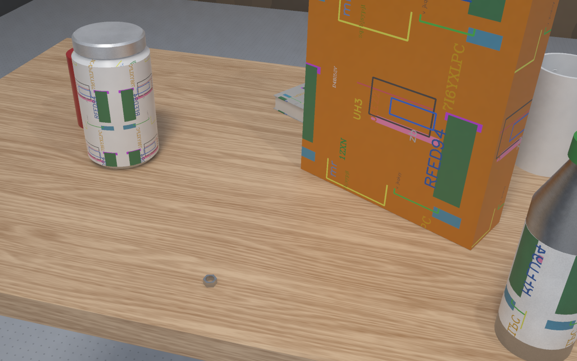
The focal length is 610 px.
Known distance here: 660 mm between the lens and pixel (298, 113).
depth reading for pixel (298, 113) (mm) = 660
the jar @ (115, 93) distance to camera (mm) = 525
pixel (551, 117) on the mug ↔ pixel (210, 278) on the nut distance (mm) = 337
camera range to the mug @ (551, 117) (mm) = 552
